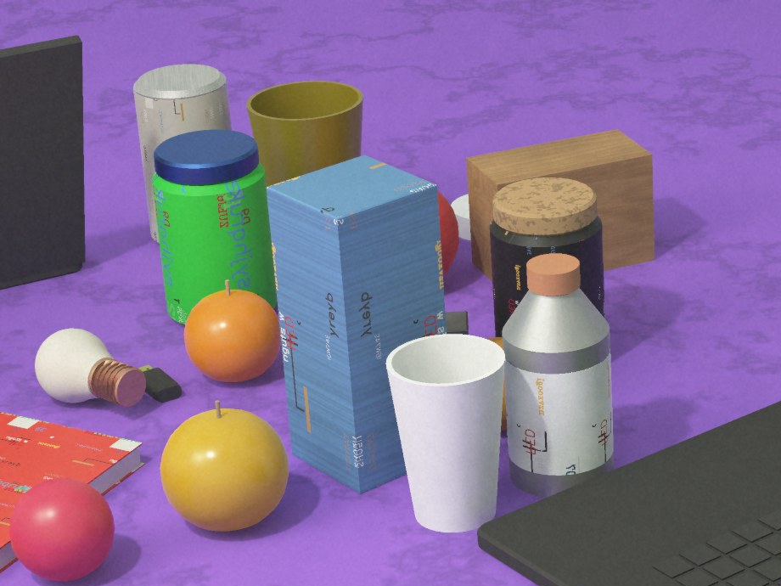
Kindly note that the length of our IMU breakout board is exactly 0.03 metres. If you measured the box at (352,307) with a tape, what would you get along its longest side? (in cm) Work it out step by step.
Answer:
Depth ≈ 140.6 cm
Endpoints: (348, 159), (380, 484)
Size in pixels = √((380 - 348)² + (484 - 159)²) = 327 px
Focal length ≈ 2410 px
True size = depth × size in pixels / focal length = 140.6 × 327 / 2410 = 19.1 cm
